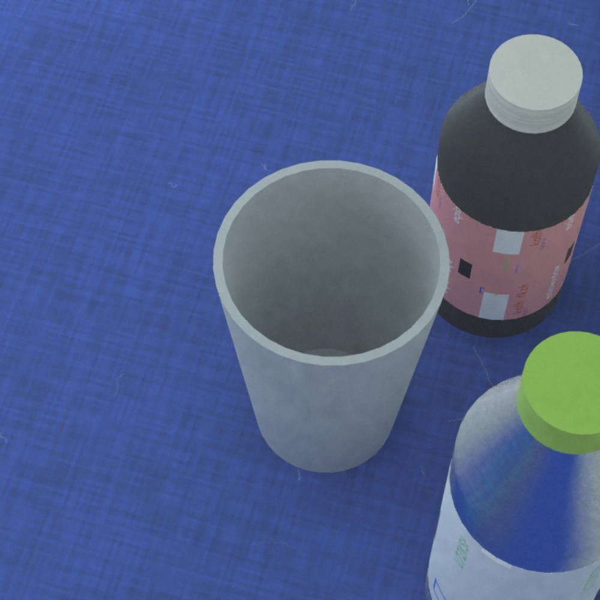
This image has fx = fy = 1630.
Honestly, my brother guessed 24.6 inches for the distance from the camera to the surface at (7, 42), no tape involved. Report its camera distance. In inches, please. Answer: Approximately 27.3 inches.
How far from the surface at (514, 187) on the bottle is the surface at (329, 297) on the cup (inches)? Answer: approx 3.4 inches
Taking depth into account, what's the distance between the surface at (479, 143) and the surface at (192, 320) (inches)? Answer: Somewhere around 5.8 inches.
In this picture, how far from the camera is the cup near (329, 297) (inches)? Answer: Its depth is about 23.2 inches.
